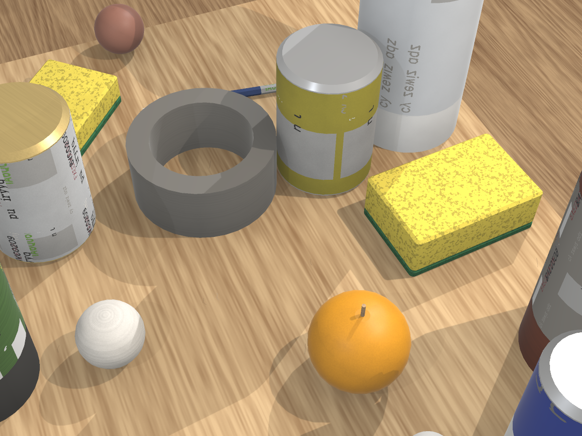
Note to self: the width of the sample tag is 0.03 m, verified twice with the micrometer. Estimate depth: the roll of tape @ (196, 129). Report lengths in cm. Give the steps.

Real size: about 10.5 cm
Edges: (128, 162), (276, 162)
Size in the image = 276 - 128 = 148 px
Focal length: about 850 px
Depth = focal length * real size / size in the image = 850 * 10.5 / 148 = 60.3 cm
